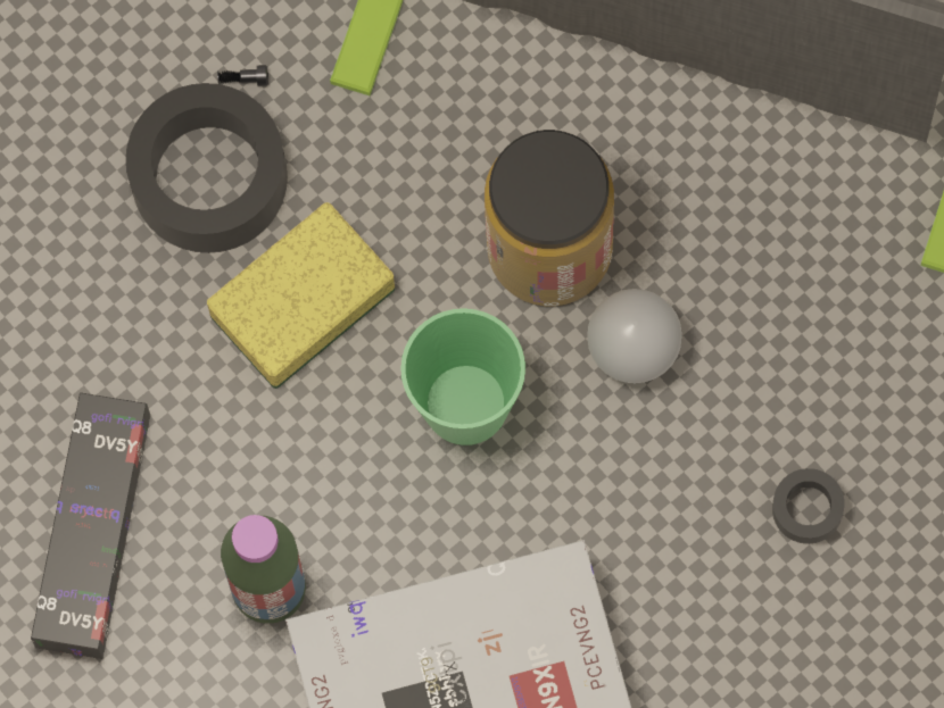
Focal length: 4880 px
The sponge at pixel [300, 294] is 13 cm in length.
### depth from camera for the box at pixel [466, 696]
The camera is 372 cm from the box at pixel [466, 696].

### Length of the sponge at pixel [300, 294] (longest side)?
13 cm.

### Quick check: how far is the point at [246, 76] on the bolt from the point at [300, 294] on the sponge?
20 cm

